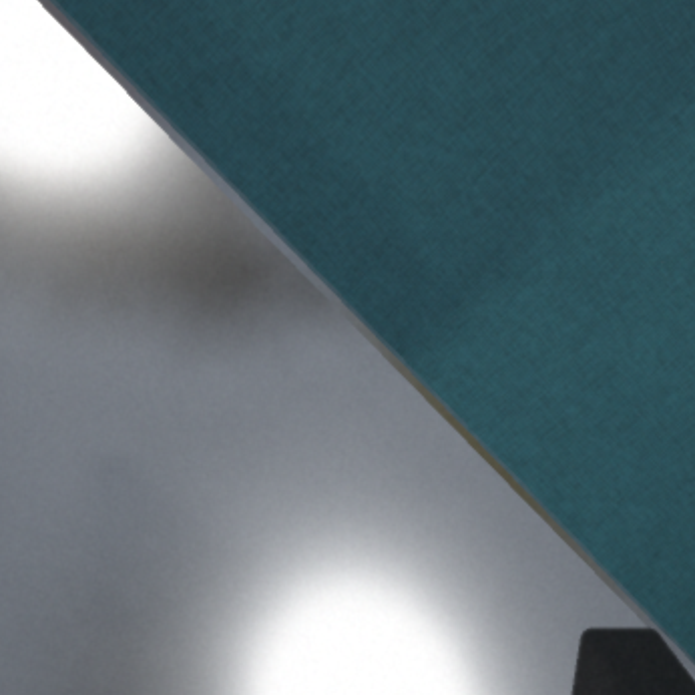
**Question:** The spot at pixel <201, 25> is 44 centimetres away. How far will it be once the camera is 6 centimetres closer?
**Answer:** 38 centimetres.

